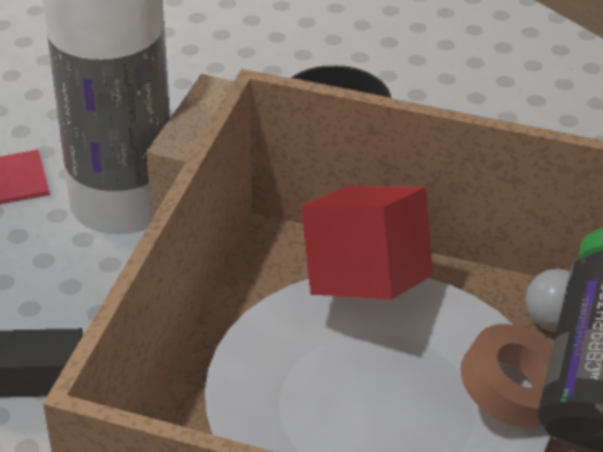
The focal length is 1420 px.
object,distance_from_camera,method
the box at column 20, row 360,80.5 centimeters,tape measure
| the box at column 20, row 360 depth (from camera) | 80.5 centimeters |
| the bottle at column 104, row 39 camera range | 81.8 centimeters |
